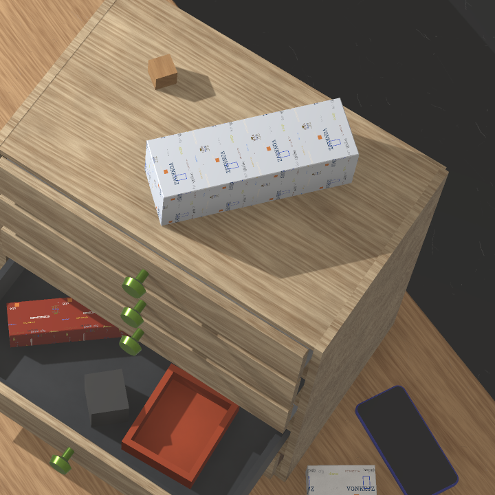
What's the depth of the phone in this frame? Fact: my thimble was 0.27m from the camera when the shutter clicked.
2.64m.
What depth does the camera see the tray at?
I'd estimate 2.55m.
